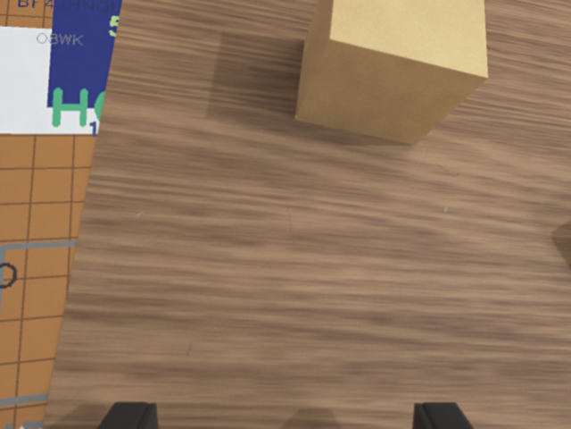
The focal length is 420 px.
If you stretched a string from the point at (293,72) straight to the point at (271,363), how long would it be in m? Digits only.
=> 0.104
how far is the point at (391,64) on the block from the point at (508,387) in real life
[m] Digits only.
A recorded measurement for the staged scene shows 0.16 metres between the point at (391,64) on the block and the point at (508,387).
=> 0.16
